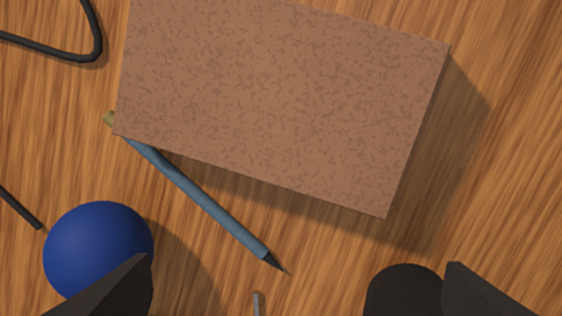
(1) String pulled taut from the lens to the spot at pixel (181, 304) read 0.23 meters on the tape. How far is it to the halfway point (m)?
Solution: 0.115 meters
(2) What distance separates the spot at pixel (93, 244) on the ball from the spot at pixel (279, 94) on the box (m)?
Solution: 0.098 meters
